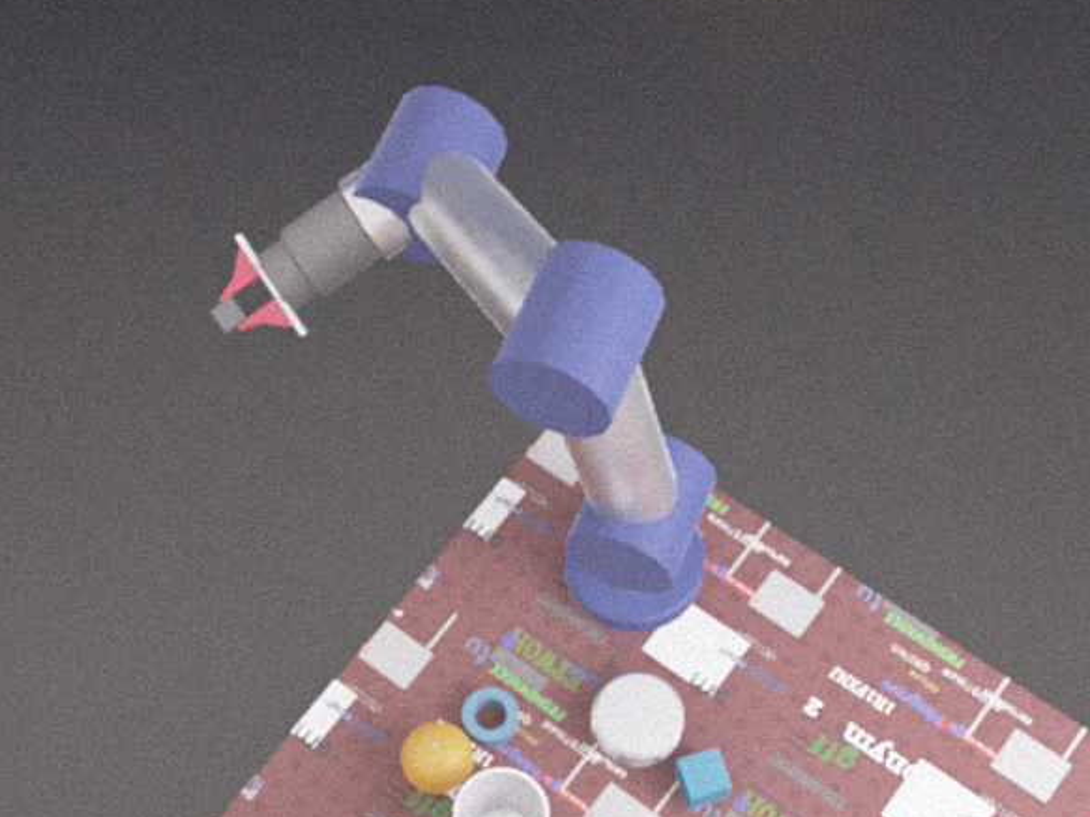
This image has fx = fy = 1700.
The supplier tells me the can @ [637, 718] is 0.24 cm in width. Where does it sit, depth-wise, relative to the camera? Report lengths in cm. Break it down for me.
0.24 cm can't be right, so I'll go by the picture.
Actual span ≈ 8.3 cm
Opposite edges: (592, 719), (682, 719)
Apparent span = 682 − 592 = 90 px
Depth = focal length × actual span ÷ apparent span = 1700 × 8.3 ÷ 90 = 156.8 cm
